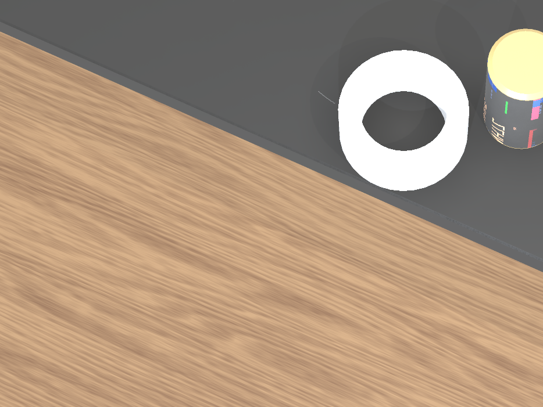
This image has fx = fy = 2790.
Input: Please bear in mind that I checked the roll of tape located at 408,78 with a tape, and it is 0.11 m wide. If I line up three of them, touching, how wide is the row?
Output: 0.33 m.
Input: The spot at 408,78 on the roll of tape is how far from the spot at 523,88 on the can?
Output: 0.14 m.
